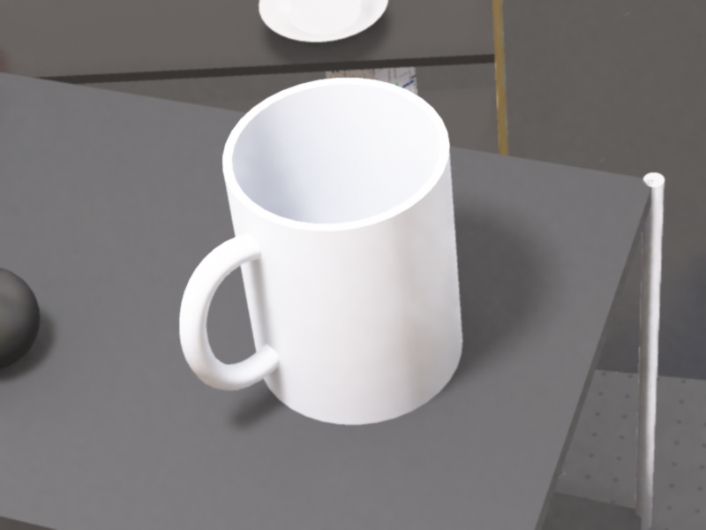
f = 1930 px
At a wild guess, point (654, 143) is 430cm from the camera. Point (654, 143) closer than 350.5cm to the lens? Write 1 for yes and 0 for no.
1
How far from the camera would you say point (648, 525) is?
~101.6cm
